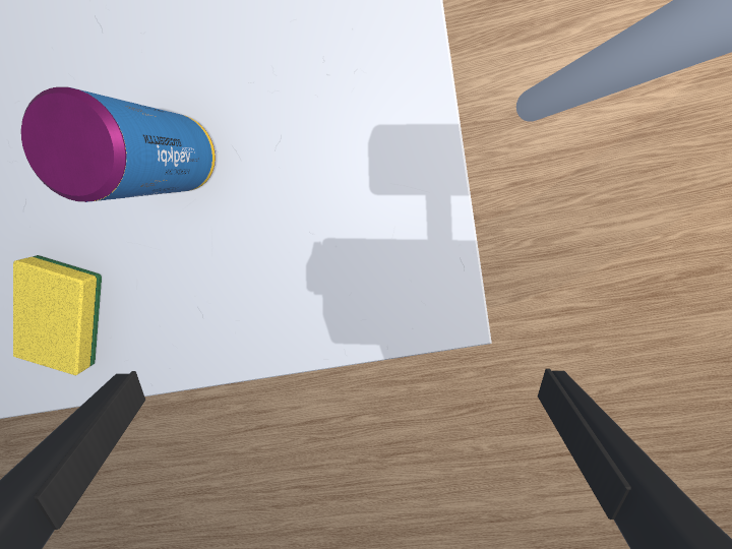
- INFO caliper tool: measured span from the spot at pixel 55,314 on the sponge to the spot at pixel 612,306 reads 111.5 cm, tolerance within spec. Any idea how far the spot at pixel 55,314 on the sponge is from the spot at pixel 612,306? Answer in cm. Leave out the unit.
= 111.5
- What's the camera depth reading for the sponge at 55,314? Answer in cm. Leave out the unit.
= 28.8
